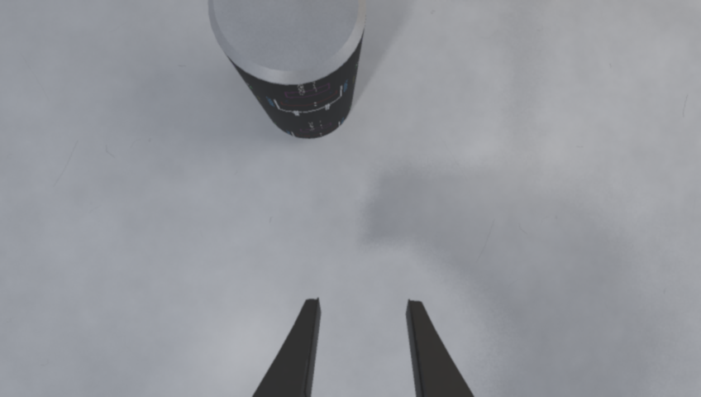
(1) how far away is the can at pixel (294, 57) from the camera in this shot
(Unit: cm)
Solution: 12.9
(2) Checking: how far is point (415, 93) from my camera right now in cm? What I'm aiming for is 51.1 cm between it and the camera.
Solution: 24.5
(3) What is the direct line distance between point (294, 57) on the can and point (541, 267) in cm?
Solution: 25.5
